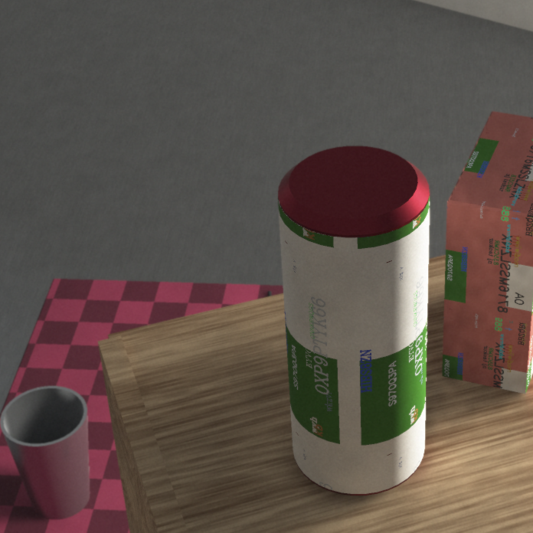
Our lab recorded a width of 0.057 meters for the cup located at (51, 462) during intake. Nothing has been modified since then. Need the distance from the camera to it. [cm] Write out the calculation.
Real span = 5.7 cm (from the question)
Opposite edges: (12, 454), (88, 451)
Span in the image = √((88 - 12)² + (454 - 451)²) = 76 px
Focal length ≈ 1370 px
Distance = focal length × real span / span in the image = 1370 × 5.7 / 76 = 102.8 cm
